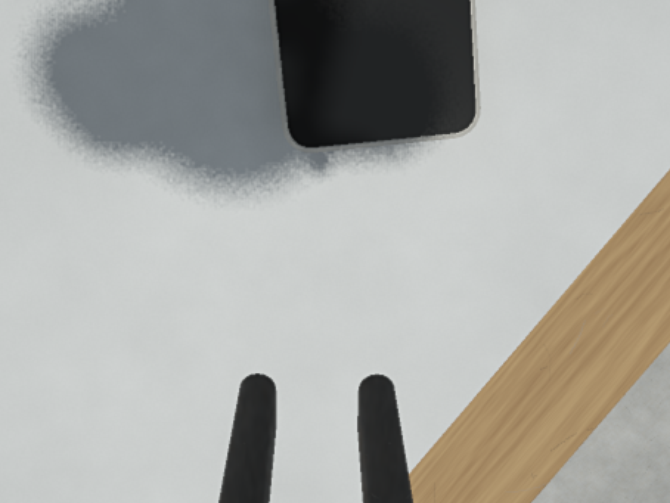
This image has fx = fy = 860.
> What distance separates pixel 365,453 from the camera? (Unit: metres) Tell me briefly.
It's about 0.15 m away.
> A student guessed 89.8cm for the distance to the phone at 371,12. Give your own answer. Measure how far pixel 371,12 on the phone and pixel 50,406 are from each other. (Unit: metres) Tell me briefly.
Estimated: 0.185 m.
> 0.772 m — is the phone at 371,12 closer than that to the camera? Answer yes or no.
yes
